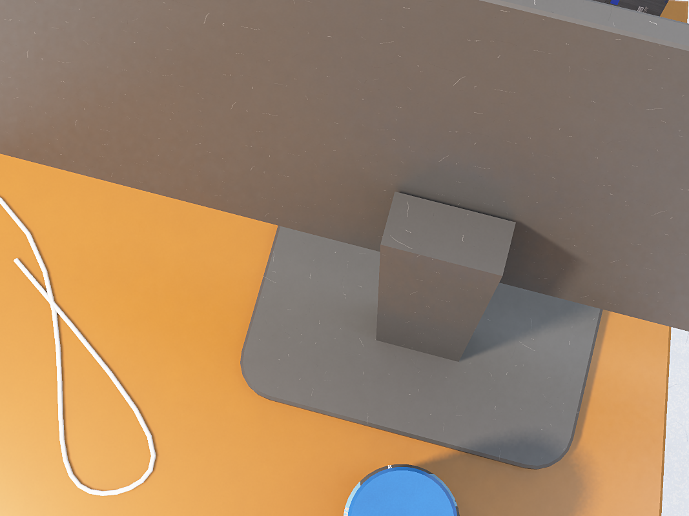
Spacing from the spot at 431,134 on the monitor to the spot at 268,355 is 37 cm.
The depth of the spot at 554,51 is 37.6 cm.
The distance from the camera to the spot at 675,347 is 174.5 cm.
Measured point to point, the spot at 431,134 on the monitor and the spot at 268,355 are 37 cm apart.
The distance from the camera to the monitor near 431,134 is 47.9 cm.
